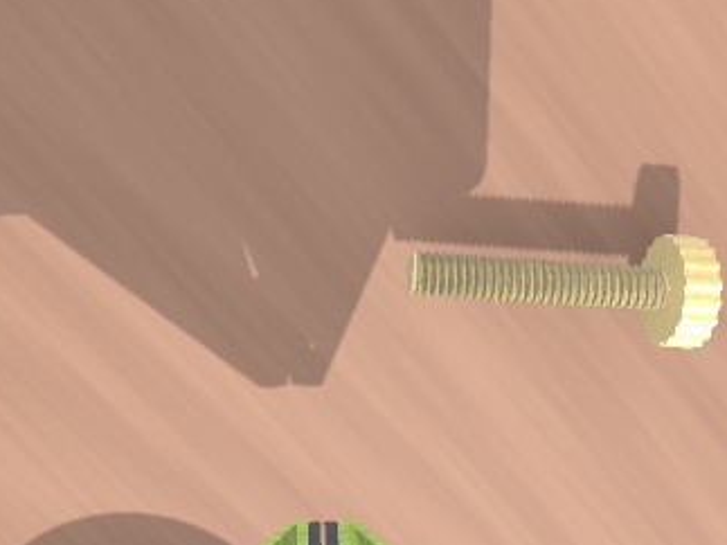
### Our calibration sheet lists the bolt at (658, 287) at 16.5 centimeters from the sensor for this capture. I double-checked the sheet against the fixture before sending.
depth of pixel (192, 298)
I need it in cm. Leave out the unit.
17.3

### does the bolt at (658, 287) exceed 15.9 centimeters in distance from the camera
Yes.

